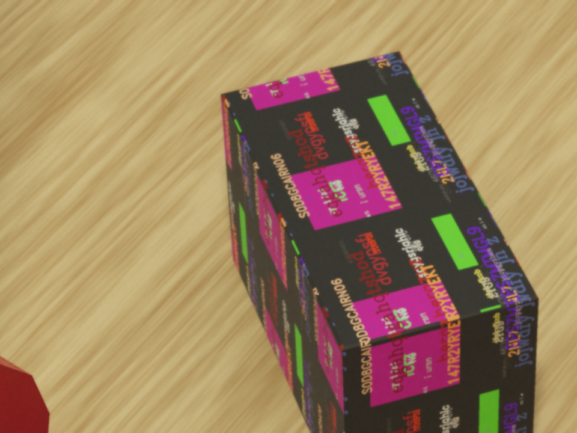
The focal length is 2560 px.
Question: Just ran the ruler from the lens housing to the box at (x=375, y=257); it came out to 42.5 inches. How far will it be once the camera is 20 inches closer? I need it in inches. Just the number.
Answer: 22.5

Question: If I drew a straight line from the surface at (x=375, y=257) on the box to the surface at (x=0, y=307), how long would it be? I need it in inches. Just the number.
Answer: 8.8

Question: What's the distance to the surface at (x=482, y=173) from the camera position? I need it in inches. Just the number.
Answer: 50.1

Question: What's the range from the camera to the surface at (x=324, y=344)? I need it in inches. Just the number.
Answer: 42.3

